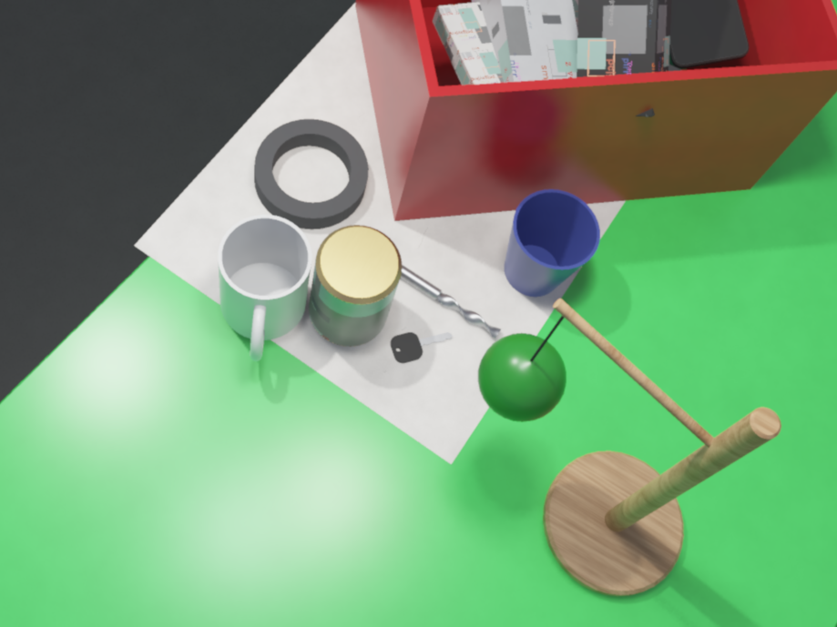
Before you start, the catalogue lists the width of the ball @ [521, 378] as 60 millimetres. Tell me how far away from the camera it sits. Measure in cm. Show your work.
Real size ≈ 6.0 cm (from the question)
Opposite edges: (477, 377), (566, 377)
Apparent size = 566 − 477 = 89 px
Focal length ≈ 1080 px
Distance from the camera = focal length × real size ÷ apparent size = 1080 × 6.0 ÷ 89 = 72.8 cm
